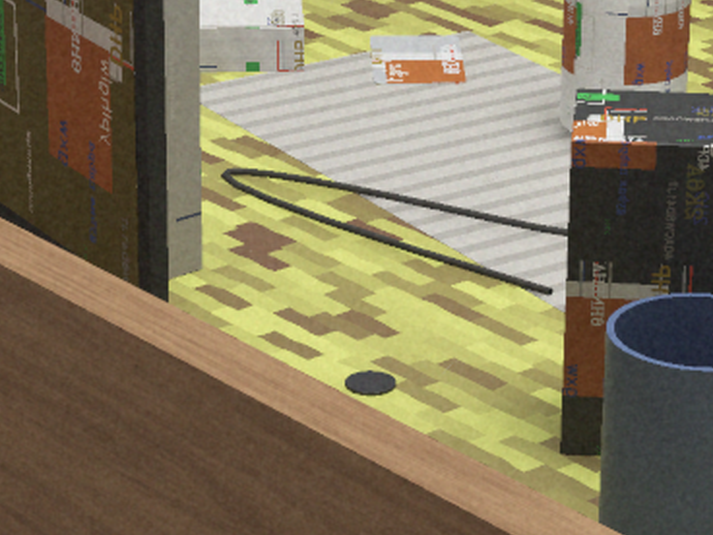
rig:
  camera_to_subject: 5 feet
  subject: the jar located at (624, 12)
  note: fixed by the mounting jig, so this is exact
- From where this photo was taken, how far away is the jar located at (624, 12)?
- 5 feet
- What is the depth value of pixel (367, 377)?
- 4 feet
